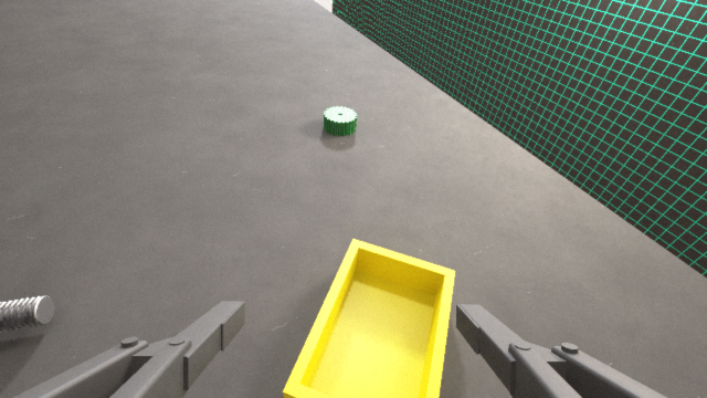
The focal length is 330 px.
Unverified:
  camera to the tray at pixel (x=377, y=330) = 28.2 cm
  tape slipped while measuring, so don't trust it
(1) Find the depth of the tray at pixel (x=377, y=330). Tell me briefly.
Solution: It's about 24.9 cm away.
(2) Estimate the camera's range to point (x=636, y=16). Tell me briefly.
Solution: Somewhere near 46.5 cm.
